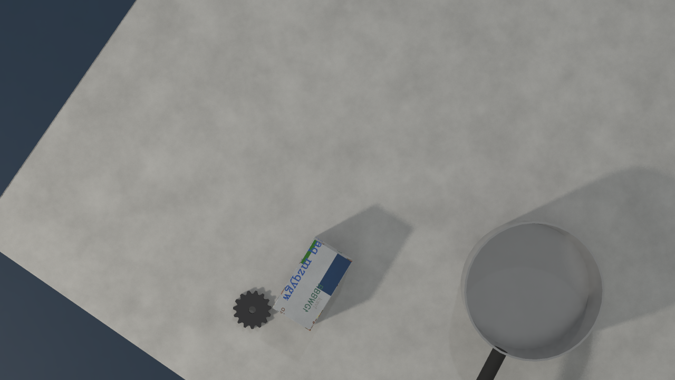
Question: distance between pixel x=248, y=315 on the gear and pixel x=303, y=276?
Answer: about 0.4 ft

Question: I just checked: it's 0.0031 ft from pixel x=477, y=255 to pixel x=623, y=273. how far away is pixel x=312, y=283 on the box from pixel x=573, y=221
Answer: about 1.3 ft

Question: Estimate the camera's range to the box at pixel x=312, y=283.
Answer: about 8.2 ft

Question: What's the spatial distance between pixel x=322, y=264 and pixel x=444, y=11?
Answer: about 1.4 ft

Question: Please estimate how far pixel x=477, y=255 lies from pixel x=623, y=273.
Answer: 0.0031 ft can't be right. It looks like about 0.7 ft.

